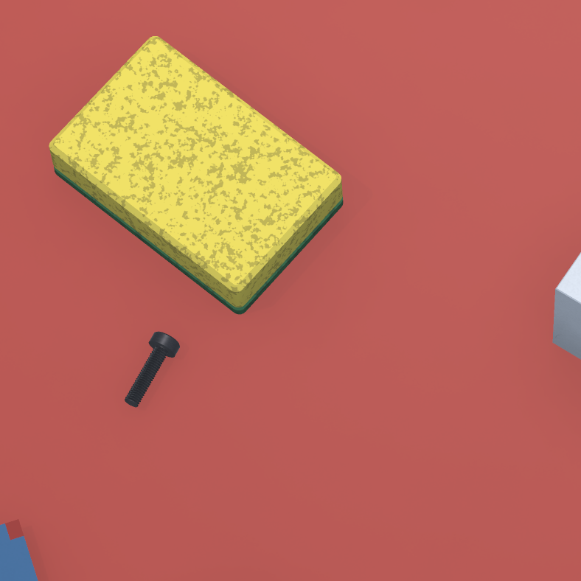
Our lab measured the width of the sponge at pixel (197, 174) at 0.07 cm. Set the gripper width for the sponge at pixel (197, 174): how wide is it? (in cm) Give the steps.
0.07 cm can't be right, so I'll go by the picture.
Depth ≈ 156.3 cm
Endpoints: (143, 242), (249, 106)
Apparent span = √((249 − 143)² + (242 − 106)²) = 172 px
Focal length ≈ 4040 px
Physical span = depth × apparent span ÷ focal length = 156.3 × 172 ÷ 4040 = 6.7 cm
